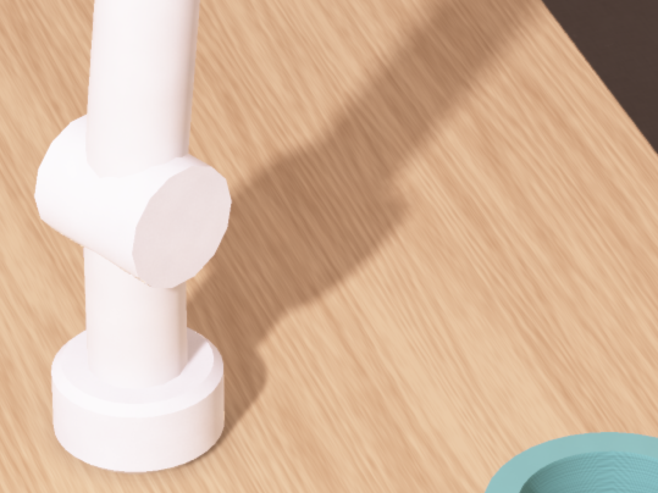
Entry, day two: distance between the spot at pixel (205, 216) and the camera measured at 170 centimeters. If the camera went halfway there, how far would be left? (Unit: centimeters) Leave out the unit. 85
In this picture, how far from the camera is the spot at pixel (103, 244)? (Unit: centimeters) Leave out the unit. 169
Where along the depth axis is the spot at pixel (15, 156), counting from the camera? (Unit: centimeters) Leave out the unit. 190
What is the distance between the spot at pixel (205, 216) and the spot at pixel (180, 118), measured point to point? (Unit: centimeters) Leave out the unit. 4
